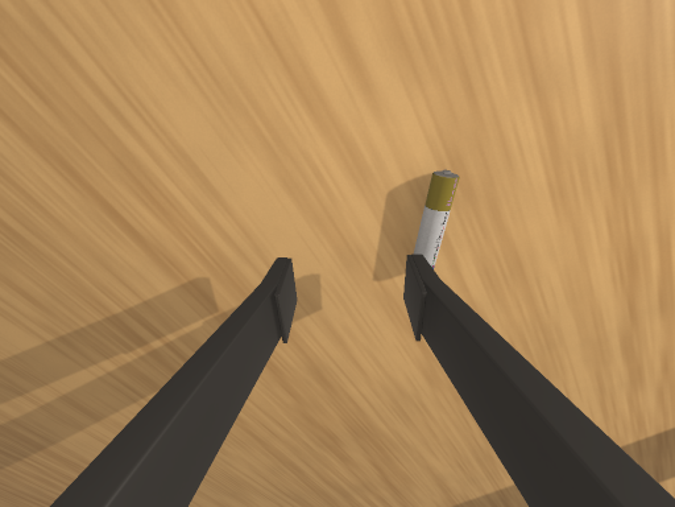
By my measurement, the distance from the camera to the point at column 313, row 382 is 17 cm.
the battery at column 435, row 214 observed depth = 10.7 cm
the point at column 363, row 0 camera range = 8.5 cm
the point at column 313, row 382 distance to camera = 17 cm
